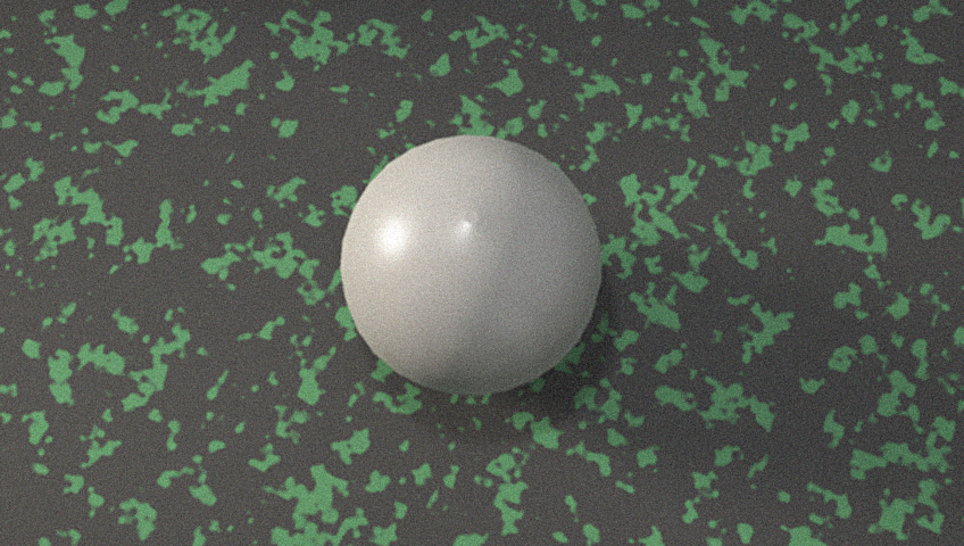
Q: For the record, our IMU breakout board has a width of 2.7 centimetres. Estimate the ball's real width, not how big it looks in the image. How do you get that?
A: Distance from the camera ≈ 34.6 cm
Edge pixels: (347, 231), (595, 298)
Span in the image = √((595 - 347)² + (298 - 231)²) = 257 px
Focal length ≈ 1300 px
Real span = distance from the camera × span in the image / focal length = 34.6 × 257 / 1300 = 6.8 cm
